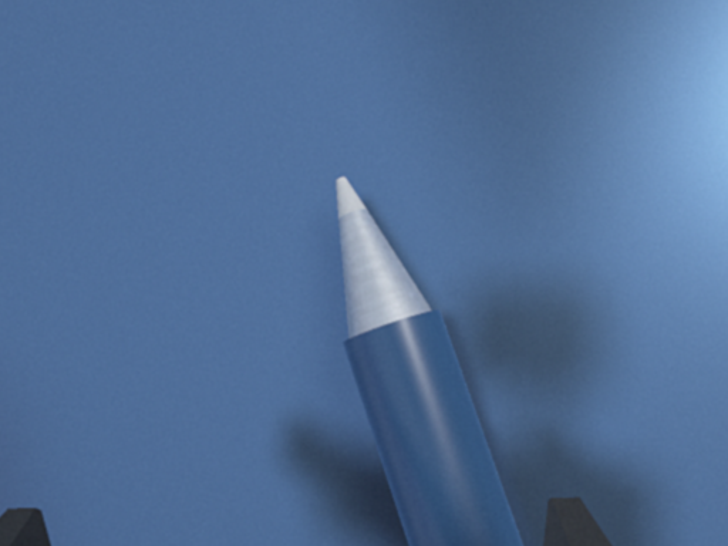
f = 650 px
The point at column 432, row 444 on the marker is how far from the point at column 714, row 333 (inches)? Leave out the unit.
2
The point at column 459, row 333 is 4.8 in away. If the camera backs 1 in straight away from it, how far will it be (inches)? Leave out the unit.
5.8
